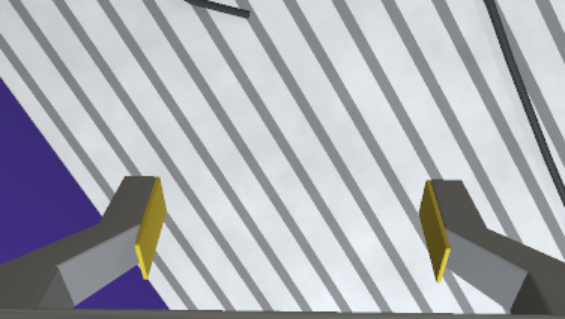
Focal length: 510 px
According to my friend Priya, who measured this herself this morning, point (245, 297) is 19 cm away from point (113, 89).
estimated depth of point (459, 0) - 32.8 cm
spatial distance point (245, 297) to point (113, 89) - 19 cm
